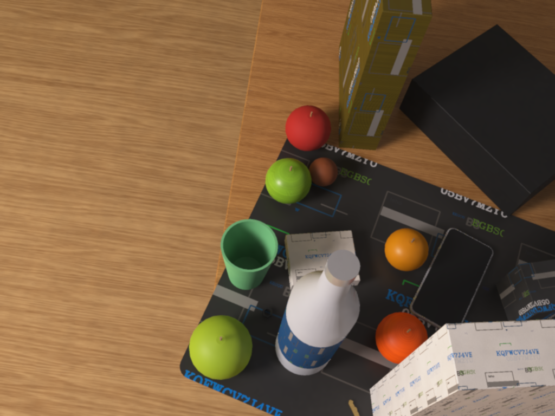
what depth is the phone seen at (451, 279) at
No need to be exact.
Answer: 89 cm.
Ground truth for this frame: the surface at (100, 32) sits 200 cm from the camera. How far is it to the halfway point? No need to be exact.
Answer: 100 cm.
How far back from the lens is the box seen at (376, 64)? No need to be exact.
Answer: 78 cm.
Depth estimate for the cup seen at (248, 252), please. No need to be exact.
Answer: 85 cm.
